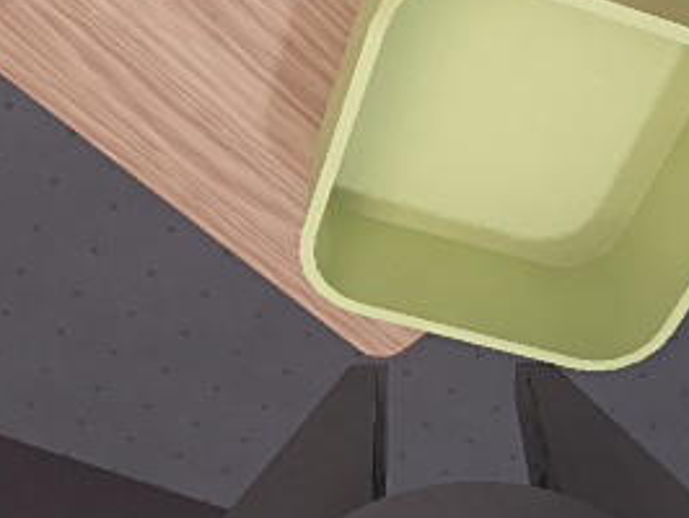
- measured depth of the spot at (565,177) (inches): 13.4
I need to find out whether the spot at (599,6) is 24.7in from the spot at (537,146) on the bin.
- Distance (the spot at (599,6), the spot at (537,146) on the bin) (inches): 3.9
